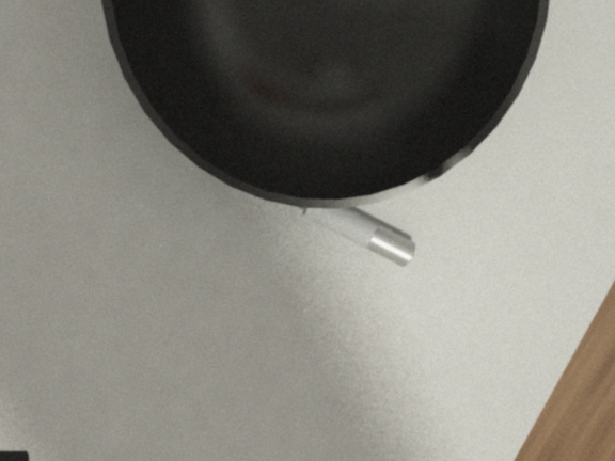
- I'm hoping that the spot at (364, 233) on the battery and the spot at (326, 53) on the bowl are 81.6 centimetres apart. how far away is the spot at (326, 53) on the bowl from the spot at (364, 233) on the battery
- 6.7 centimetres
